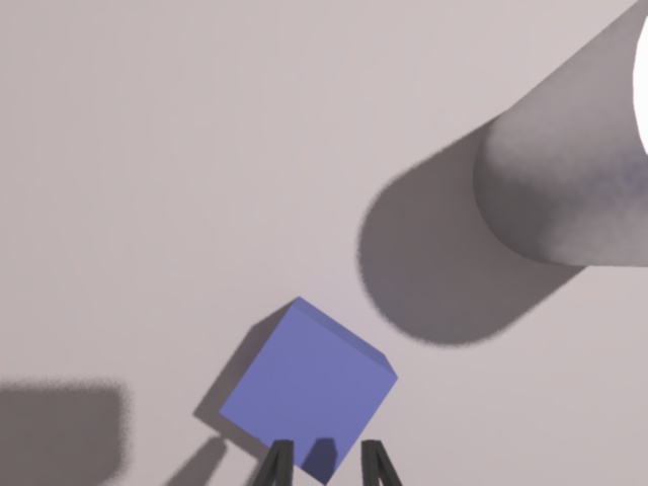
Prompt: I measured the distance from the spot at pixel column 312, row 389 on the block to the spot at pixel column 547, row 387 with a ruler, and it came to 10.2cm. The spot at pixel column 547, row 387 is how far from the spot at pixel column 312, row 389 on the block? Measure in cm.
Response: 10.2cm

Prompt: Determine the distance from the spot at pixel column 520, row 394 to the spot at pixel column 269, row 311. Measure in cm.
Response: about 10.6cm

